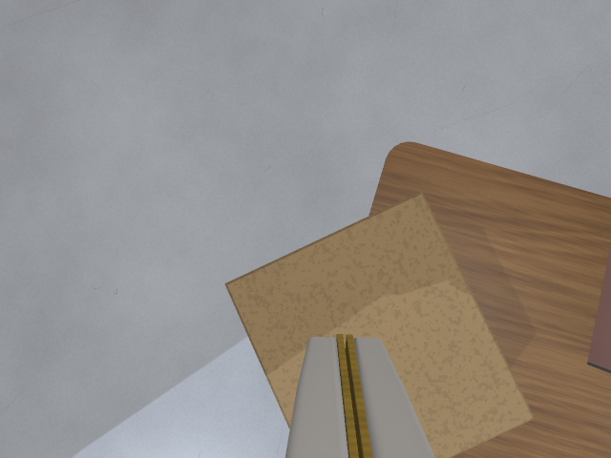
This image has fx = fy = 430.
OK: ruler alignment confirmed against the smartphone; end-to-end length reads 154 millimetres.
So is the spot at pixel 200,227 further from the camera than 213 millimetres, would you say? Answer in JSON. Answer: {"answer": false}
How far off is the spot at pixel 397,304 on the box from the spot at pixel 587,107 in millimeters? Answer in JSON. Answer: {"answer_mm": 109}
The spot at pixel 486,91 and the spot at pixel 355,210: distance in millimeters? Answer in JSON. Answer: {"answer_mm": 67}
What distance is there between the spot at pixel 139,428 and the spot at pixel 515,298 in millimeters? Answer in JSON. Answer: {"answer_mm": 145}
